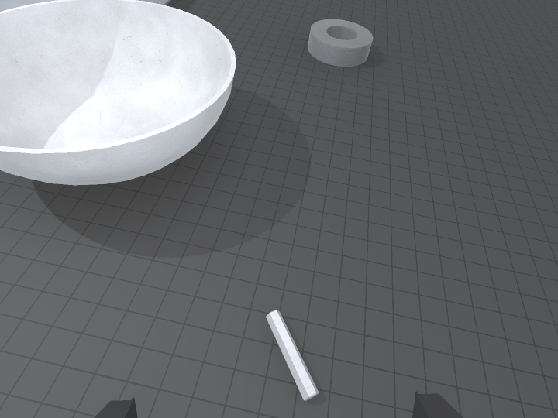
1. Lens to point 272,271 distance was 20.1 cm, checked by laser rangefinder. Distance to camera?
20.1 cm
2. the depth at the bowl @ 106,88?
28.4 cm
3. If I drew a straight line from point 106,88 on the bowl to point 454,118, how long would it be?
31.1 cm
